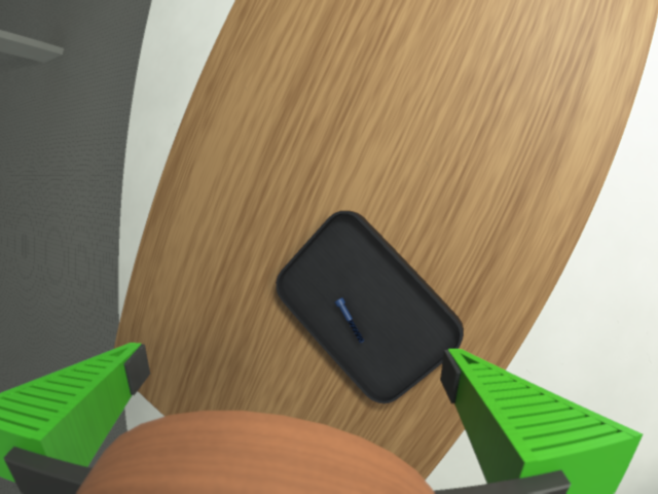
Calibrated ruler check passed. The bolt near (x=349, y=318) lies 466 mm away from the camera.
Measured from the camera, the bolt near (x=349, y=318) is 466 mm away.
